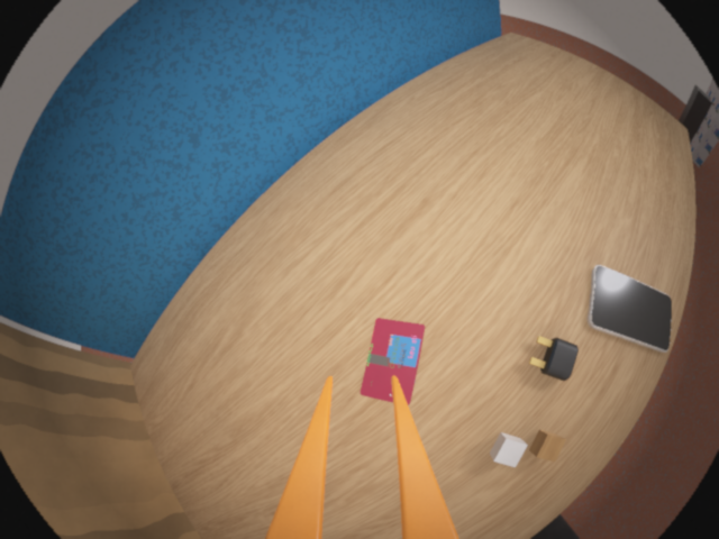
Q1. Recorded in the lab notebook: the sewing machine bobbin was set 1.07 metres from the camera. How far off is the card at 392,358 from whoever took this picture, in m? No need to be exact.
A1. 0.24 metres

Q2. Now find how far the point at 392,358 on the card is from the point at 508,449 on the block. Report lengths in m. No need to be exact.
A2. 0.15 metres

